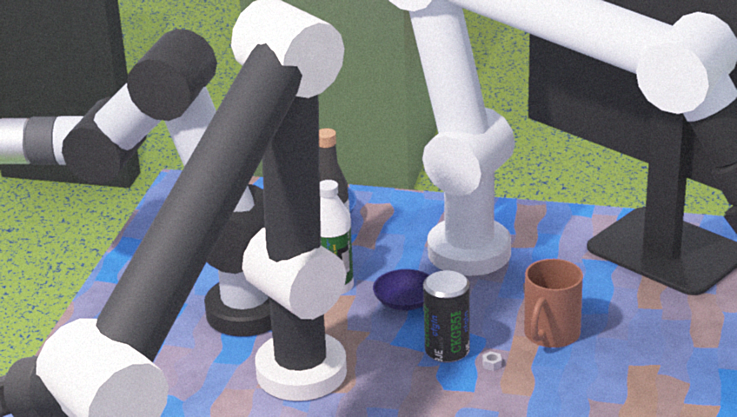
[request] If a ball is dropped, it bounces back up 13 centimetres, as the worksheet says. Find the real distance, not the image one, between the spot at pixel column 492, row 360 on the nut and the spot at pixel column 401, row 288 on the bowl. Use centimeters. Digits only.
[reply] 24
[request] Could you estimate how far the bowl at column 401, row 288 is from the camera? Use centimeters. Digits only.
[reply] 236
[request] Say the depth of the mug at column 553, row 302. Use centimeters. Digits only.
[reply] 219
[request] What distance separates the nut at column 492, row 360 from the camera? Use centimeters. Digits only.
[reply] 218
